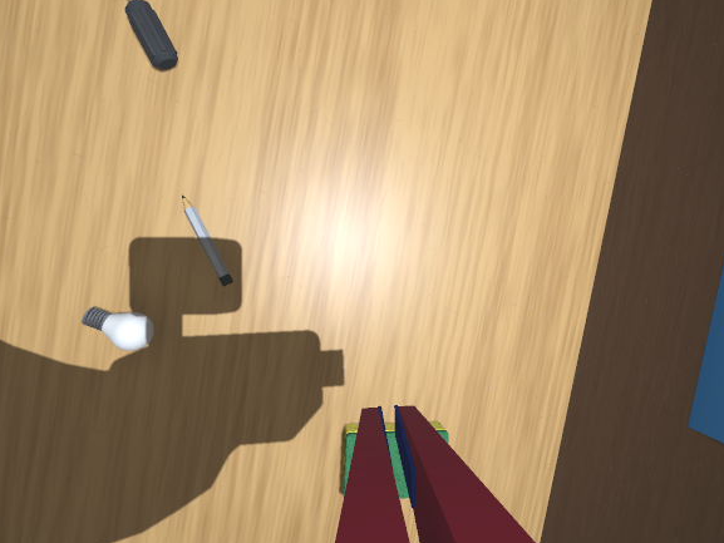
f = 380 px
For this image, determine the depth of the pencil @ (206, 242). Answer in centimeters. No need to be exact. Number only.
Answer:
34
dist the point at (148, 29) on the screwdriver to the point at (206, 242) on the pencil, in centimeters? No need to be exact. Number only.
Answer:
18
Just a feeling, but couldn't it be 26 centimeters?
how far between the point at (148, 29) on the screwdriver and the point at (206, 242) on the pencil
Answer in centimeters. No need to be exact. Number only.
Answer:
18
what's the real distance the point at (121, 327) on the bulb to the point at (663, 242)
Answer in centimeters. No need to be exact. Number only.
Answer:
175
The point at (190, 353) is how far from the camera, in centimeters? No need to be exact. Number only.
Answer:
36
